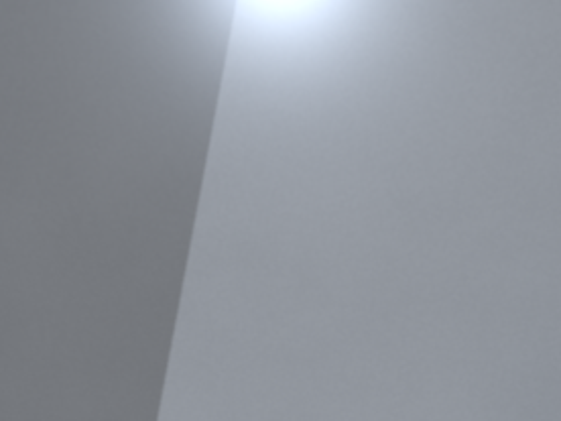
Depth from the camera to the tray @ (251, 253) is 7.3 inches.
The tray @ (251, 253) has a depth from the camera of 7.3 inches.
